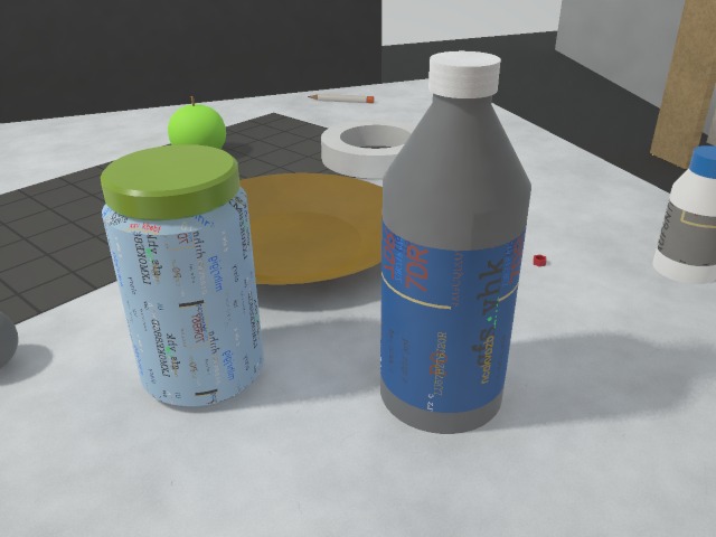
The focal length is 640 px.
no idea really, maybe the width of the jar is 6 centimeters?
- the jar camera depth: 31 centimeters
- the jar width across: 7 centimeters
